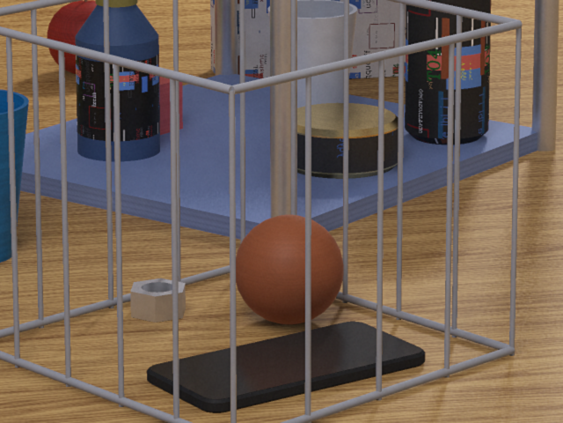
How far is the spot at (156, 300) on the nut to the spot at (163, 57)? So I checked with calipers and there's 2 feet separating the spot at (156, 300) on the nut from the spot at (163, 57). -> 2 feet
